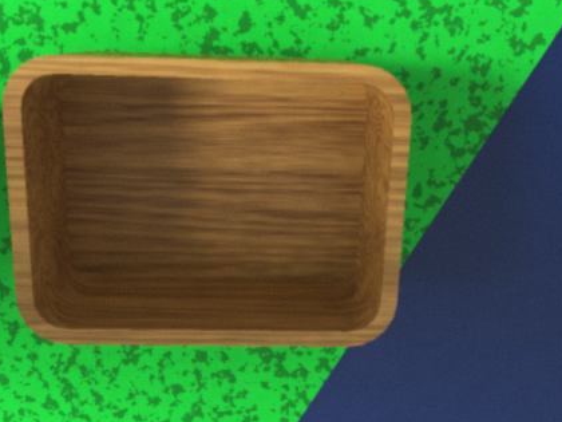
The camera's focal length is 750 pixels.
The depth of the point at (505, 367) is 270 mm.
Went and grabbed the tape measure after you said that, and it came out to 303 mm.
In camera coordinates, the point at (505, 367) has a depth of 303 mm.
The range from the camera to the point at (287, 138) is 273 mm.
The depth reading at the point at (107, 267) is 280 mm.
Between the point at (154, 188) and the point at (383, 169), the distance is 87 mm.
